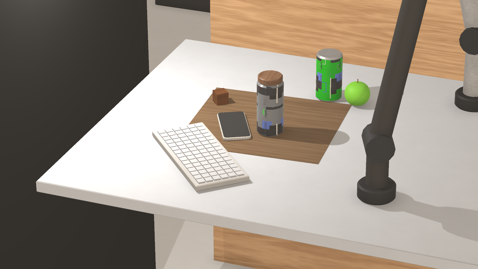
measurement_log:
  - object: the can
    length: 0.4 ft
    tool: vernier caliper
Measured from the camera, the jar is 11.2 ft away.
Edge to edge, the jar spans 0.2 ft.
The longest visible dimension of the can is 0.4 ft.
